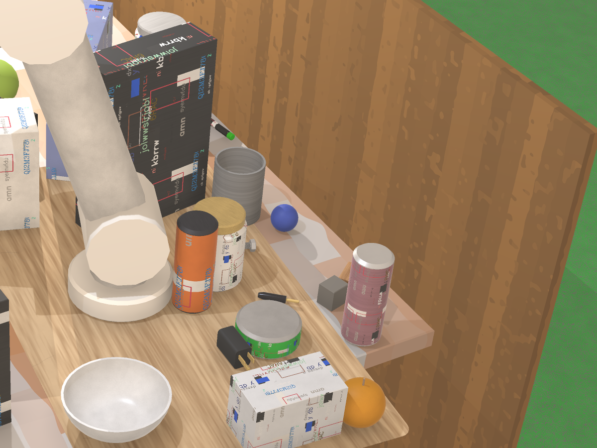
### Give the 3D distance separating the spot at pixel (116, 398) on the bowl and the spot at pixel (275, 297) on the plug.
0.9 ft

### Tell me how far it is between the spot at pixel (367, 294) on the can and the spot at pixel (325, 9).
2.1 ft

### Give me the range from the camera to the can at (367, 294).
5.7 ft

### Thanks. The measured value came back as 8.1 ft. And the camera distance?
8.1 ft

